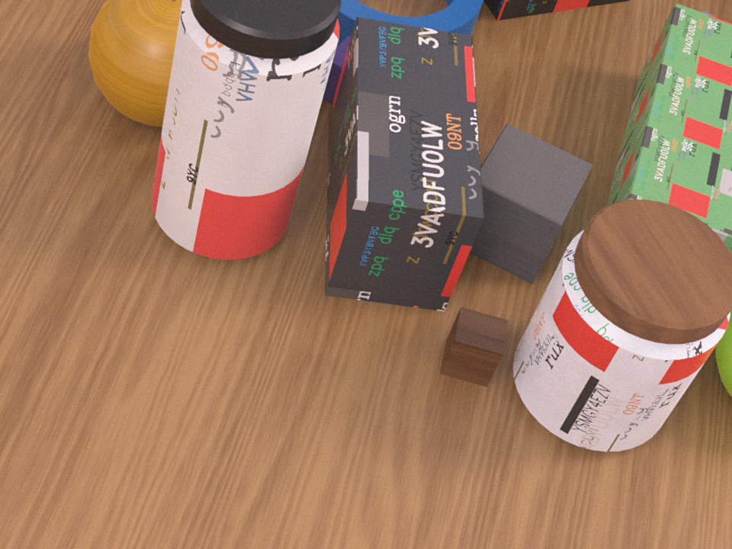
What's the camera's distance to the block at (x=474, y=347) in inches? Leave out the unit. 27.2
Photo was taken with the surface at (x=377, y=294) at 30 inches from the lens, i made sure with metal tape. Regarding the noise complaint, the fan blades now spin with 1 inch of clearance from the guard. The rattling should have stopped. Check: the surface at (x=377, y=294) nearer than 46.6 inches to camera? Yes.
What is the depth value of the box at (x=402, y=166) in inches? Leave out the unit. 28.5
